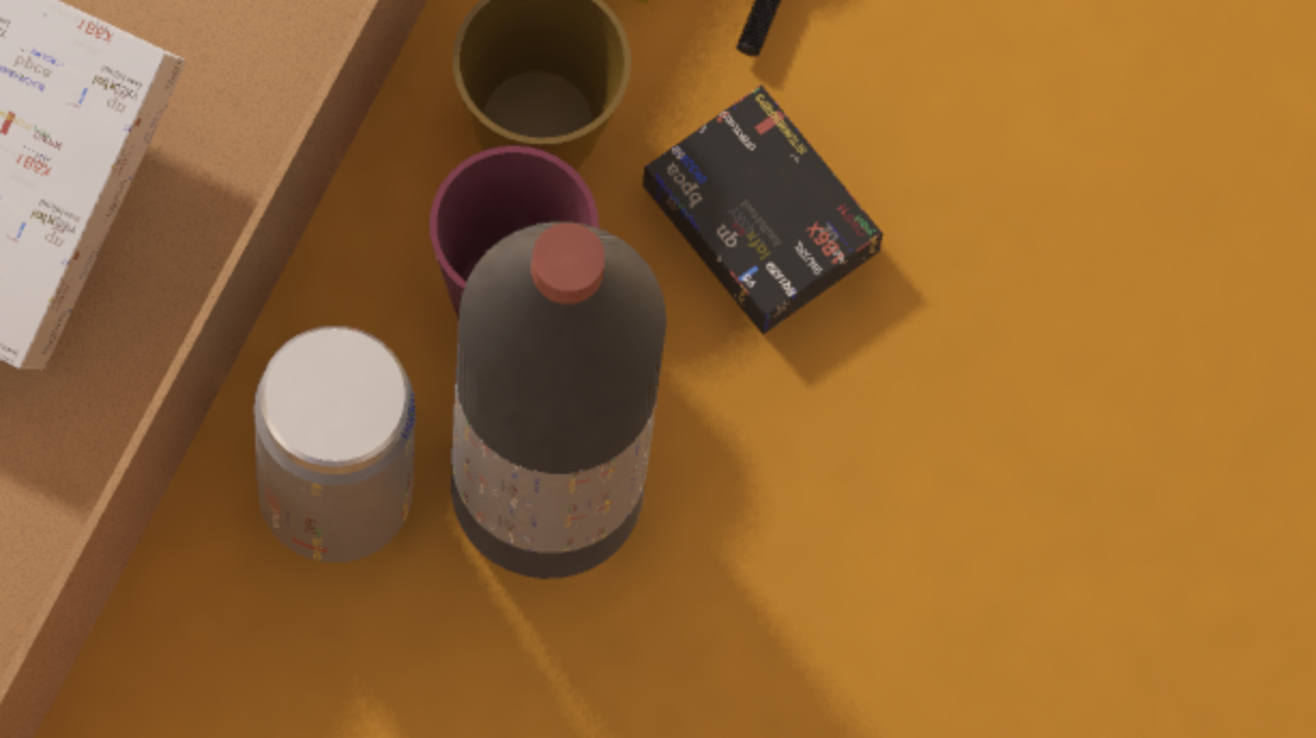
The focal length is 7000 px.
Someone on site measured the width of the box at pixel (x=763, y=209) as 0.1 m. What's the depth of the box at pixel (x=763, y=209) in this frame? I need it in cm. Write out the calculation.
Actual span = 10.0 cm (from the question)
Opposite edges: (698, 129), (826, 288)
Apparent span = √((826 − 698)² + (288 − 129)²) = 204 px
Depth = focal length × actual span ÷ apparent span = 7000 × 10.0 ÷ 204 = 343.1 cm
